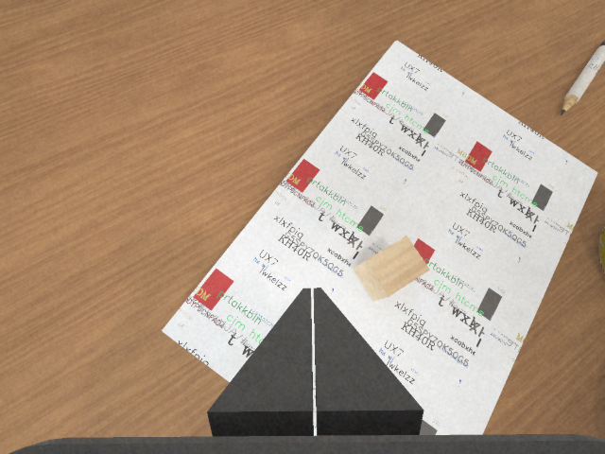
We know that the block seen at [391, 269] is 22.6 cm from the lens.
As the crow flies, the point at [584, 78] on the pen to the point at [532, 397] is 30.6 cm.
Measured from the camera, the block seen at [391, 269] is 22.6 cm away.
